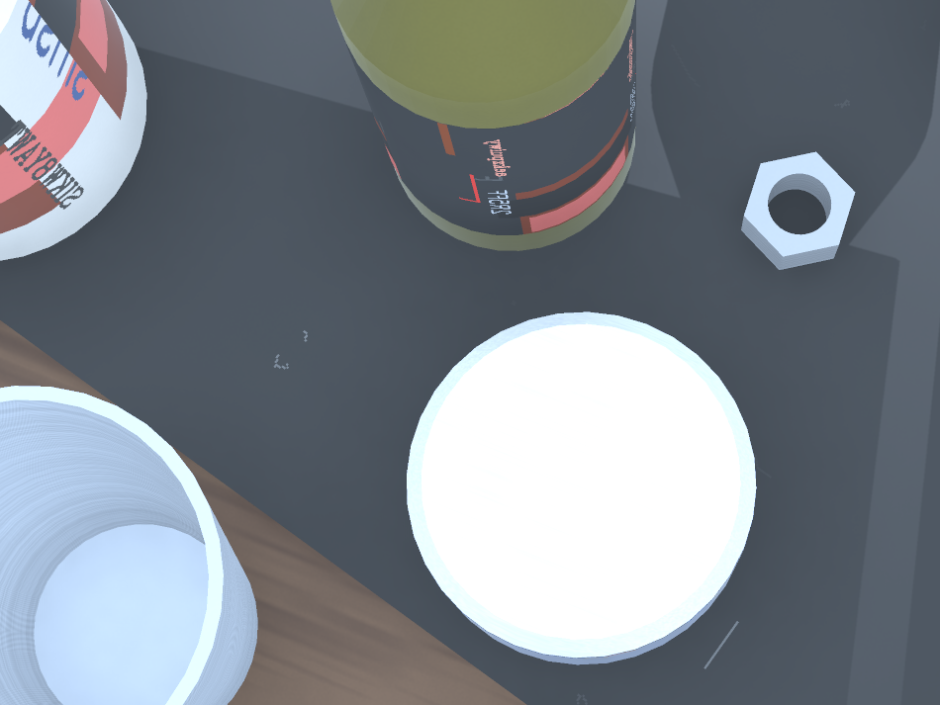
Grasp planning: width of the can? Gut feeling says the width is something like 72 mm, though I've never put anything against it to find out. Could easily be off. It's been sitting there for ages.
85 mm.
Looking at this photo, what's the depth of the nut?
510 mm.
